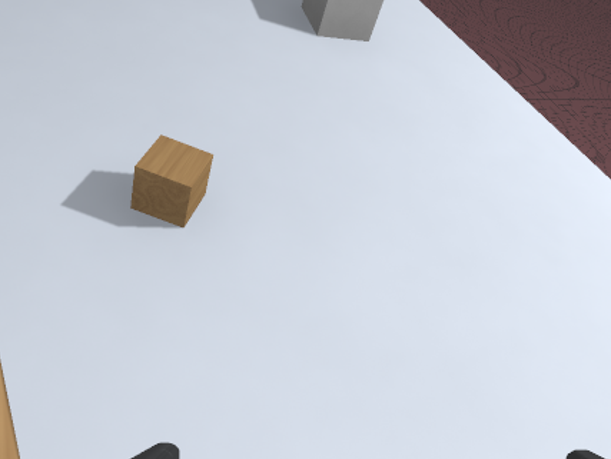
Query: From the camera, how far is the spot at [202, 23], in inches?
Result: 19.1 in
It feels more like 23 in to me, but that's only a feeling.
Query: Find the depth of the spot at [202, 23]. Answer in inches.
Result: 19.1 in
